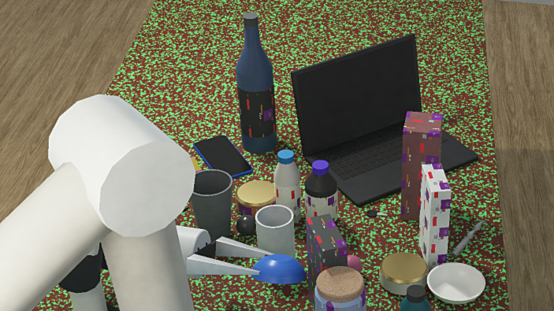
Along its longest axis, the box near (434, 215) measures 0.19 meters.
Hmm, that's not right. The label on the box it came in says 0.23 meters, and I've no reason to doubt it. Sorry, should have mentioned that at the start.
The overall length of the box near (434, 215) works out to 0.23 meters.
